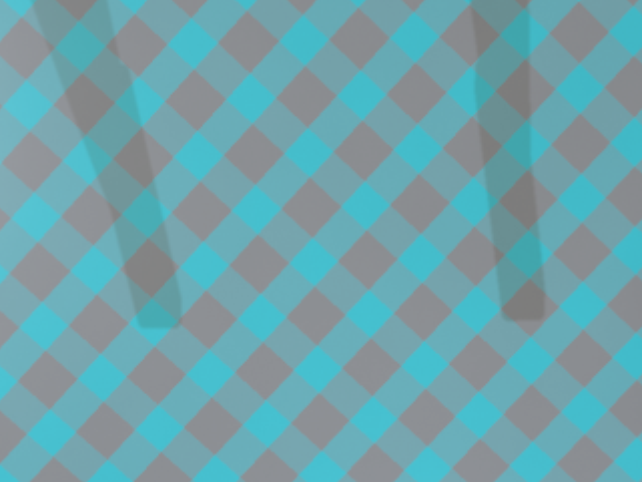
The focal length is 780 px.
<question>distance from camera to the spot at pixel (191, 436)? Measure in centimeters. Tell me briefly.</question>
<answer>The camera sees the spot at pixel (191, 436) at a depth of 18.8cm.</answer>
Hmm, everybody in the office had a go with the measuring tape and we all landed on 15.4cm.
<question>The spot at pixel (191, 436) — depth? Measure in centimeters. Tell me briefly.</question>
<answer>The camera sees the spot at pixel (191, 436) at a depth of 15.4cm.</answer>
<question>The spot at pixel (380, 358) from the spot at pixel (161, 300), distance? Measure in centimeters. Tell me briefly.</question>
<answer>The straight-line distance between the spot at pixel (380, 358) and the spot at pixel (161, 300) is 4.4cm.</answer>
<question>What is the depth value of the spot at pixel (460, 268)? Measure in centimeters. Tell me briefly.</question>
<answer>In camera coordinates, the spot at pixel (460, 268) has a depth of 15cm.</answer>
